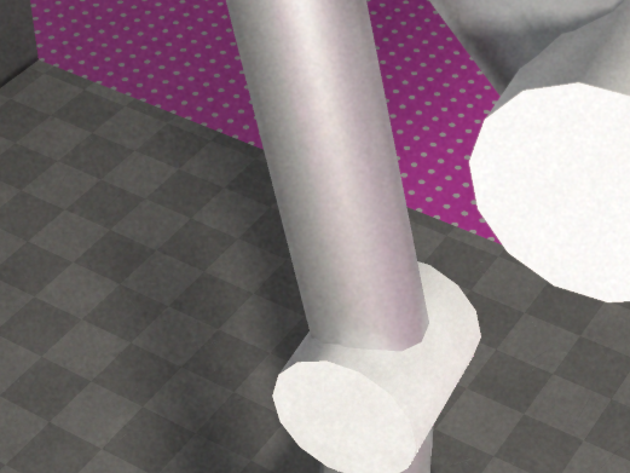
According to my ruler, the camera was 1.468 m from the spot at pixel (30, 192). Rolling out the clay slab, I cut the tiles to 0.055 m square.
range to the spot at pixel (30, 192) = 1.468 m
